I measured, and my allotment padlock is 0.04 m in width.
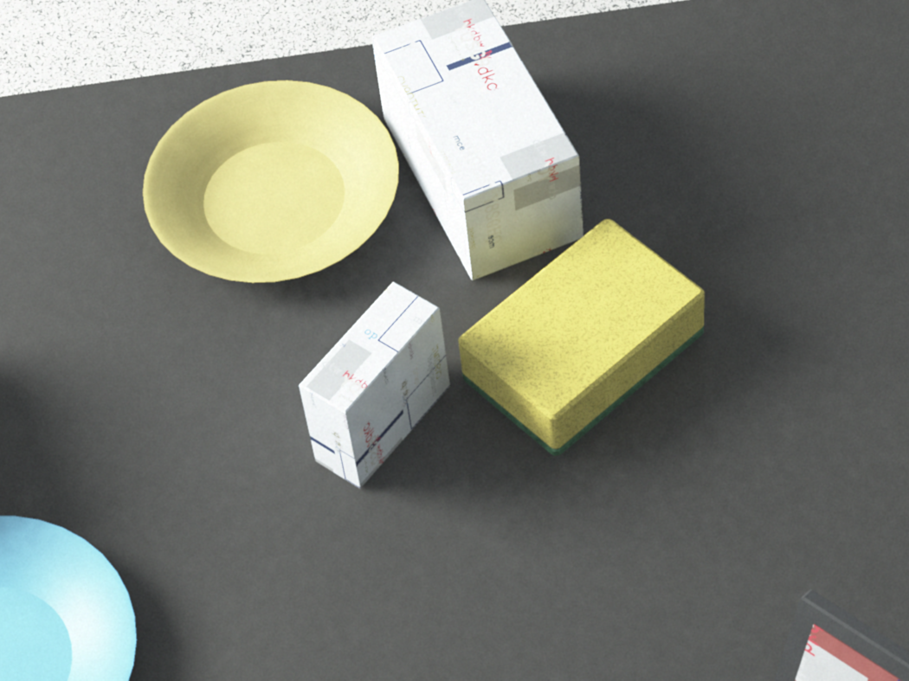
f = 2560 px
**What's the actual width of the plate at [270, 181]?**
0.15 m

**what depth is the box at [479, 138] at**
1.39 m

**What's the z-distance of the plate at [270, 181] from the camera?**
1.48 m

